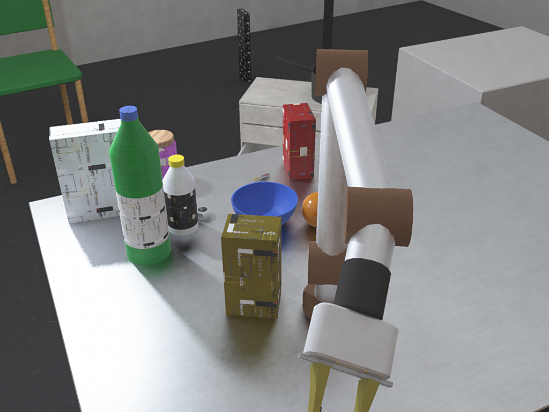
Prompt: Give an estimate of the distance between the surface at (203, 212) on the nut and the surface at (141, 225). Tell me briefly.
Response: About 0.2 m, straight-line.

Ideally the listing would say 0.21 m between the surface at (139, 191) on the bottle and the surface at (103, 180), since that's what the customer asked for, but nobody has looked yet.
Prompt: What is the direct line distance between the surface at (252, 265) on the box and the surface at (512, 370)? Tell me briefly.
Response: 0.449 m or so.

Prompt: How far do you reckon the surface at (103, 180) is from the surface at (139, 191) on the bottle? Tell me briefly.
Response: approx 0.214 m

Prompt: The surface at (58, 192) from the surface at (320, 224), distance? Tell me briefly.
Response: Approximately 2.118 m.

